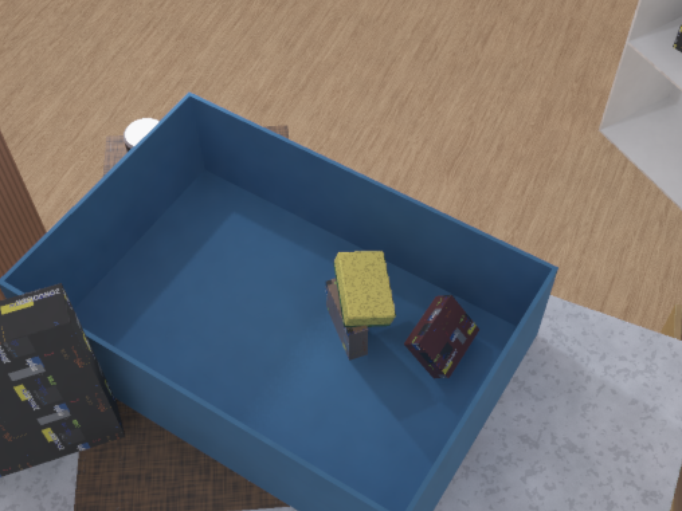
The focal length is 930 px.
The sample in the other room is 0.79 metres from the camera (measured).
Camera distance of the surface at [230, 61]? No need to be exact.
Approx. 2.7 metres
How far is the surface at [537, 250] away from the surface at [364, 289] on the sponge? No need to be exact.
Approx. 1.2 metres
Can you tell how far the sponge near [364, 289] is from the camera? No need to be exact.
Approx. 1.3 metres
